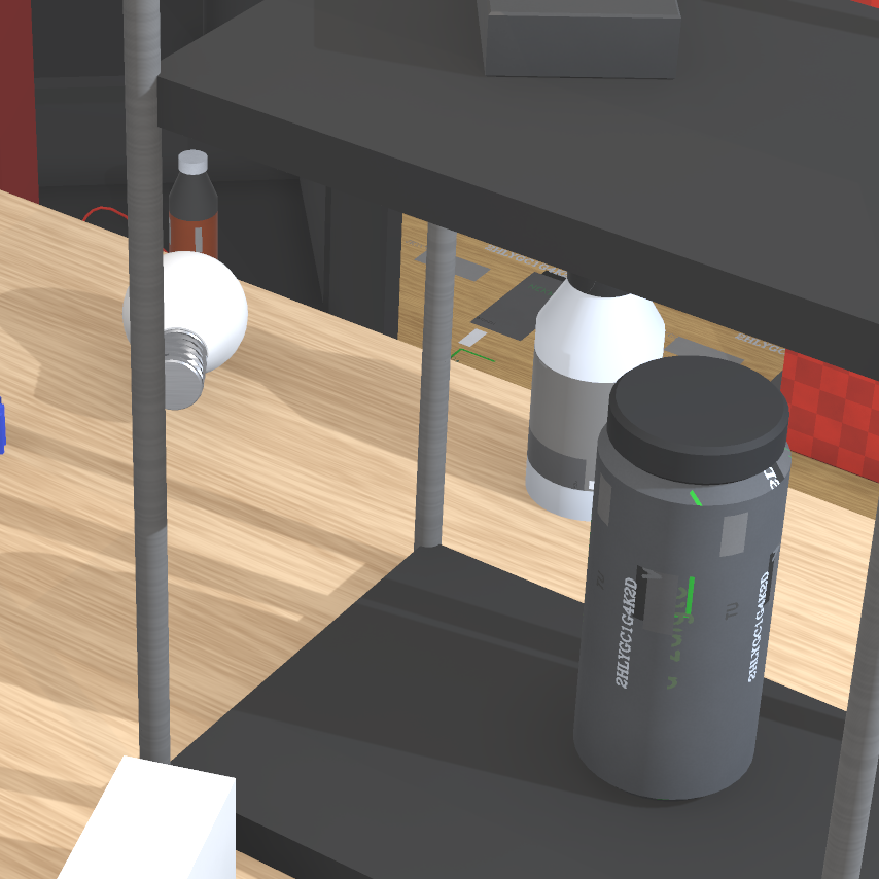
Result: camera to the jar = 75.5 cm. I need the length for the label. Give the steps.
Distance from the camera ≈ 75.5 cm (your figure)
Opposite edges: (664, 800), (702, 357)
Span in the image = sqrt((702 - 664)^2 + (800 - 357)^2) = 445 px
Focal length ≈ 2940 px
True span = distance from the camera * span in the image / focal length = 75.5 * 445 / 2940 = 11.4 cm
